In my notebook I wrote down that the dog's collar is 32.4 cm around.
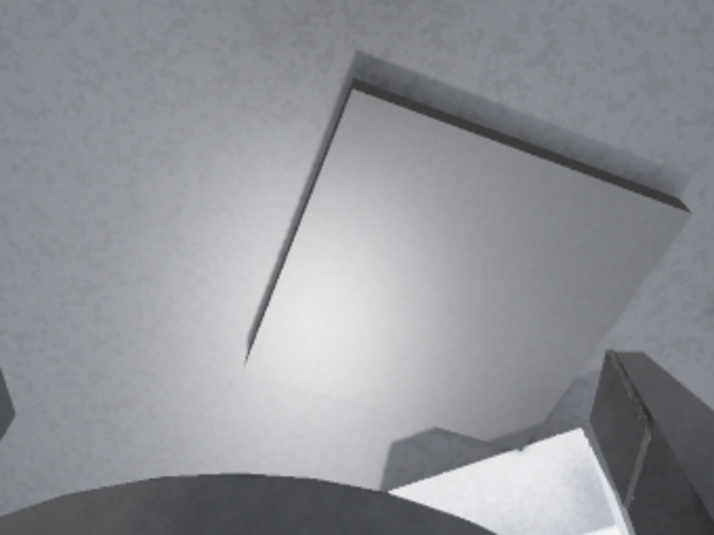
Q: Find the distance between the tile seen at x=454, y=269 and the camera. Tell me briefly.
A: Close to 21.2 cm.
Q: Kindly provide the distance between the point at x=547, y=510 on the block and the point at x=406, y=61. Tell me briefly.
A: ~15.7 cm
